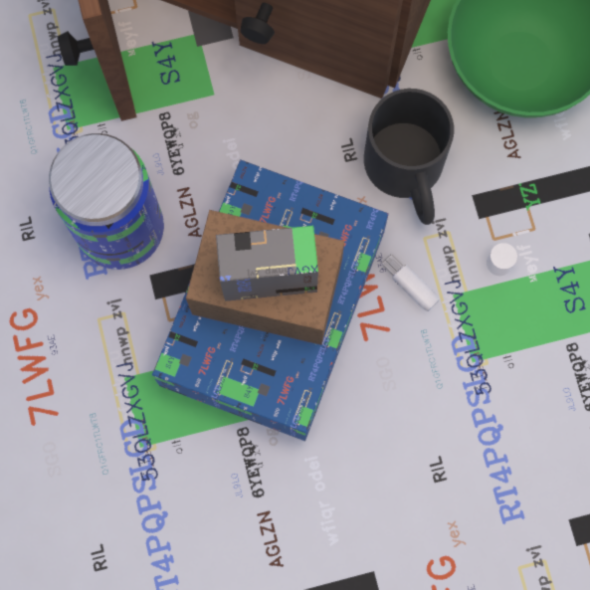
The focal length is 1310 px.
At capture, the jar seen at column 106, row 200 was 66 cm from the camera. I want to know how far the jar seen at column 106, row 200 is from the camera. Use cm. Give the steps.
Distance = 66.0 cm (from the question)
There's nothing to calculate: the depth is 66.0 cm.
